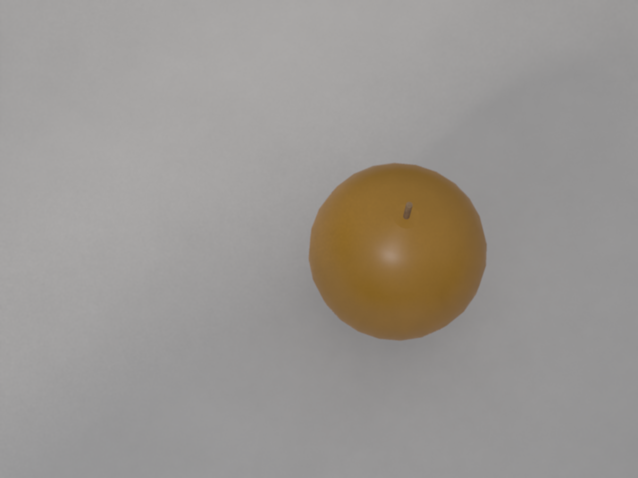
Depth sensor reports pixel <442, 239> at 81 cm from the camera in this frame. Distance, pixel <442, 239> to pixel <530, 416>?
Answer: Approx. 12 cm.
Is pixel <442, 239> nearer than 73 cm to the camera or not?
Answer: No.
